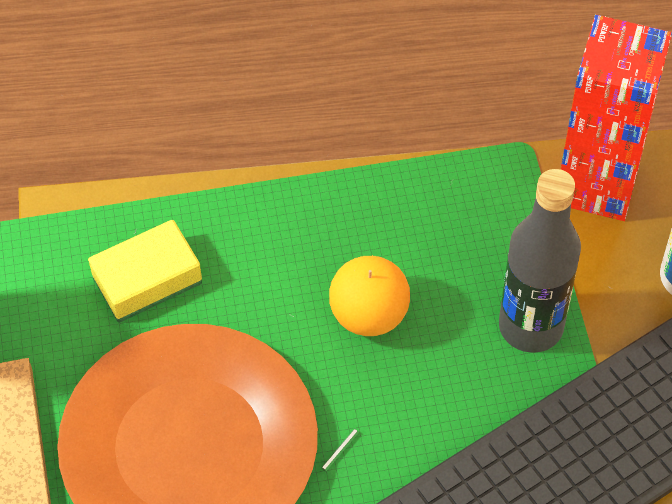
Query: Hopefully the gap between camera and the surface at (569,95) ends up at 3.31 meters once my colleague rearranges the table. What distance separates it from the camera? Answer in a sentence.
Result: Relative to the camera, the surface at (569,95) sits at a depth of 2.71 meters.
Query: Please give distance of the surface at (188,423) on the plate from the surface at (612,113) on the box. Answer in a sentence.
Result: Between the surface at (188,423) on the plate and the surface at (612,113) on the box, the distance is 0.46 meters.
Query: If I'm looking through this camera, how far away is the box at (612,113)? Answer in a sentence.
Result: The box at (612,113) is at a depth of 1.54 meters.
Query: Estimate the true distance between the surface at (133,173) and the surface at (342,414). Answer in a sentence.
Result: Taking depth into account, the surface at (133,173) and the surface at (342,414) are 1.15 meters apart.
